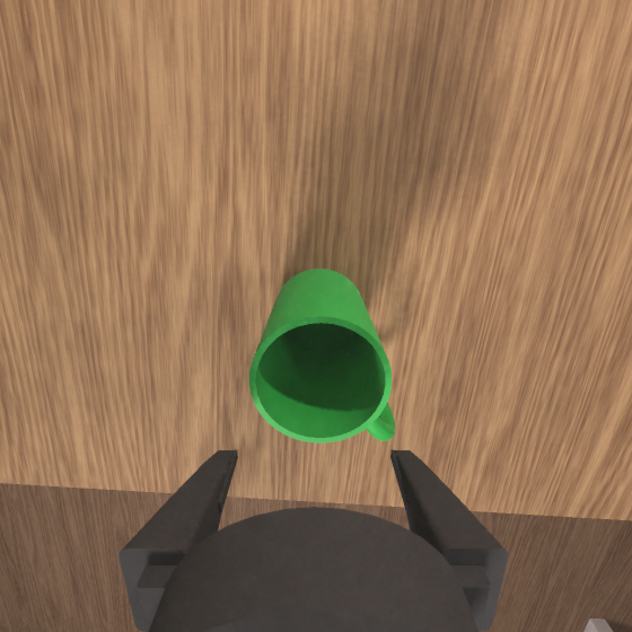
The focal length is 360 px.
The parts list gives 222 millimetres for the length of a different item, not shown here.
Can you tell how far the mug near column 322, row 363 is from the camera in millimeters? 250 millimetres
